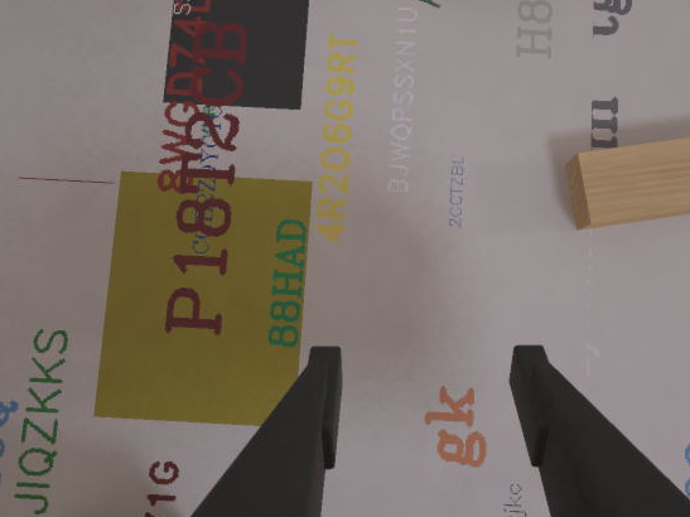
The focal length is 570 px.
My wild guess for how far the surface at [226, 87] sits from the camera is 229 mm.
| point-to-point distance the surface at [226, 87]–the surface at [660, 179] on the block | 150 mm |
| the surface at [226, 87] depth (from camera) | 203 mm |
